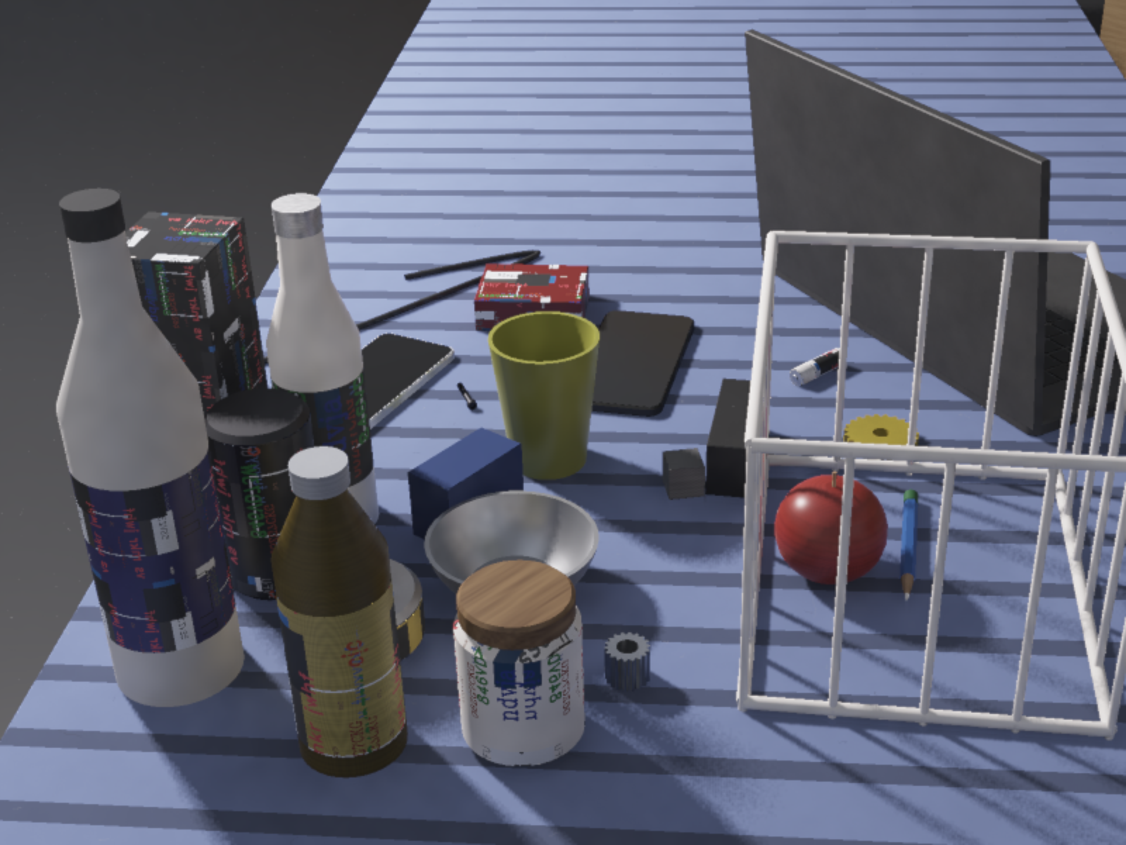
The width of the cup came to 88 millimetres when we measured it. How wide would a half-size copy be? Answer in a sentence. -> That comes to 44 millimetres.
